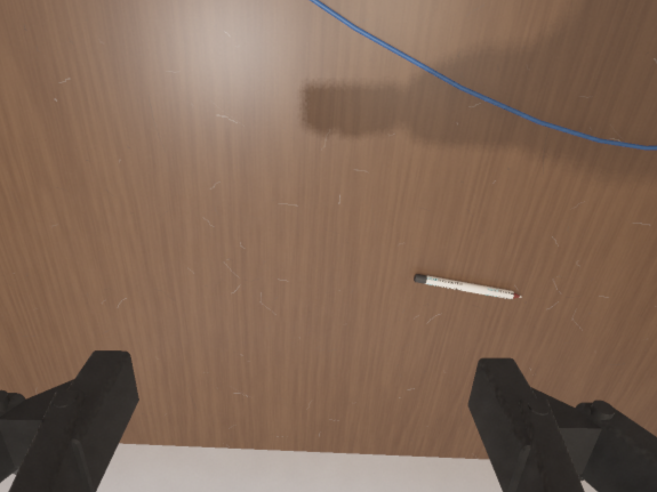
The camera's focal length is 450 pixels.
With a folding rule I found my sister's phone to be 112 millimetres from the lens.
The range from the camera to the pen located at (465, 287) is 394 millimetres.
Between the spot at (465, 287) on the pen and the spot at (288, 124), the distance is 204 millimetres.
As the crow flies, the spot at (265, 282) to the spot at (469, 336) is 200 millimetres.
